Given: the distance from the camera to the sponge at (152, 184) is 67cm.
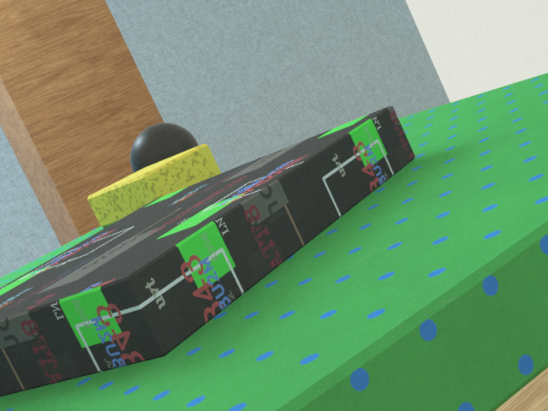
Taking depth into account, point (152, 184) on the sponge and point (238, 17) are 364.9cm apart.
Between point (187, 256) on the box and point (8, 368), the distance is 7.7cm.
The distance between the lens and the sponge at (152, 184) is 67cm.
